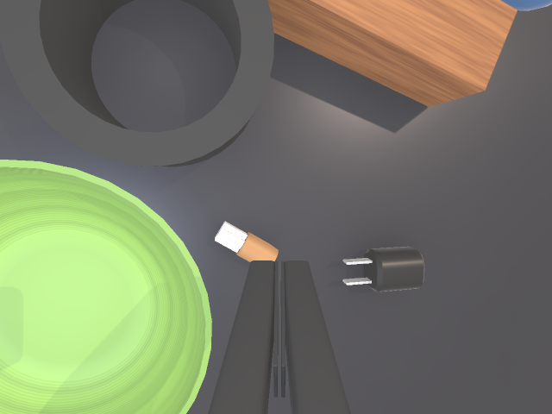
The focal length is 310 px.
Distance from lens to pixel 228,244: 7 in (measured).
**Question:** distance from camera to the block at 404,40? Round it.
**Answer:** 6 in

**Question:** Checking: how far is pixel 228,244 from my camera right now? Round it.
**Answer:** 7 in

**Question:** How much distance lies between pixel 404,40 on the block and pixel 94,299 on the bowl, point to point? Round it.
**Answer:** 8 in

